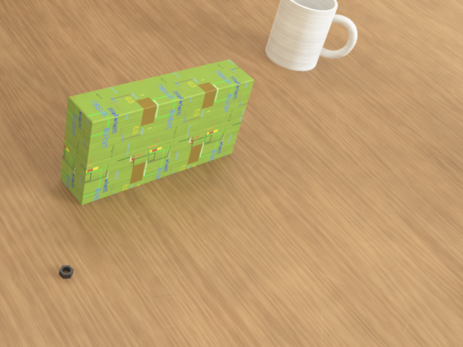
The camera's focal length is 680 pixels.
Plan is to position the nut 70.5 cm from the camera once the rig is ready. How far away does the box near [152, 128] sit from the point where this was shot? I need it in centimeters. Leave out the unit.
58.3
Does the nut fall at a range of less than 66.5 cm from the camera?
Yes.
